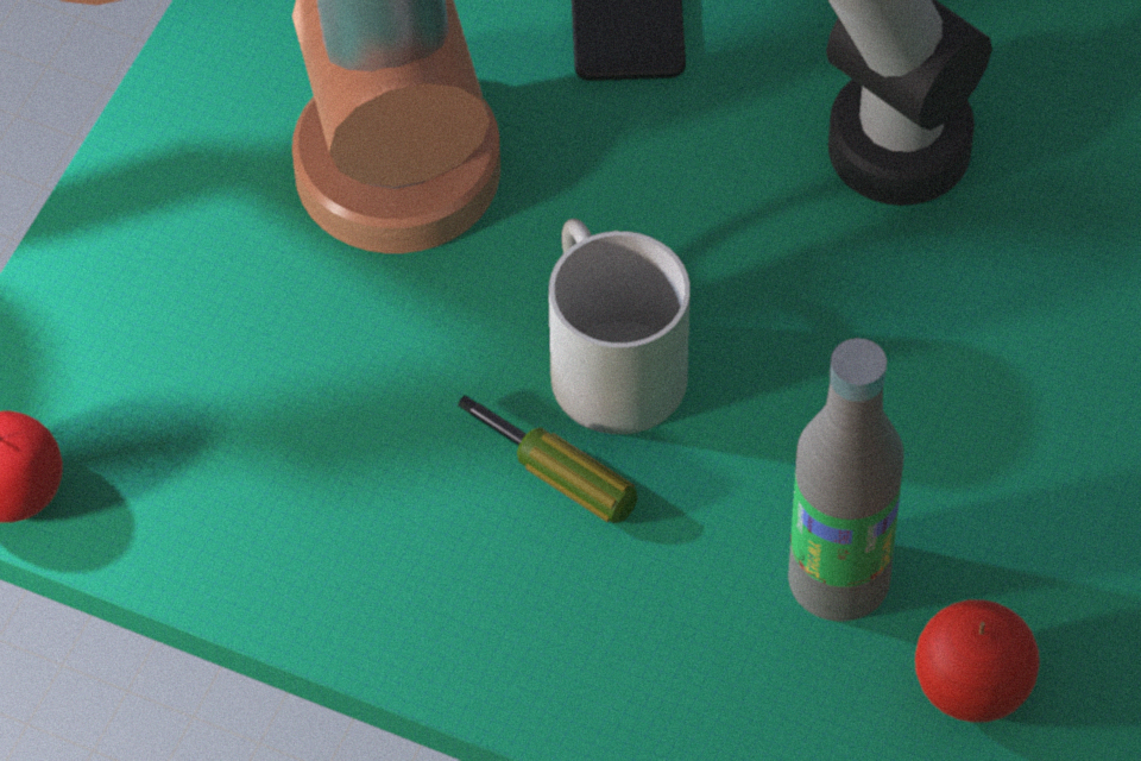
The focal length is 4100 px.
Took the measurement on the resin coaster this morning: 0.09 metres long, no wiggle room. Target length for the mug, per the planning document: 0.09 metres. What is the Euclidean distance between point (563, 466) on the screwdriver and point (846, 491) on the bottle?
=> Approximately 0.22 metres.
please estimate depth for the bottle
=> Approximately 2.29 metres.
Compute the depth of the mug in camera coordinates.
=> Approximately 2.51 metres.
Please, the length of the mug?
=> Approximately 0.12 metres.
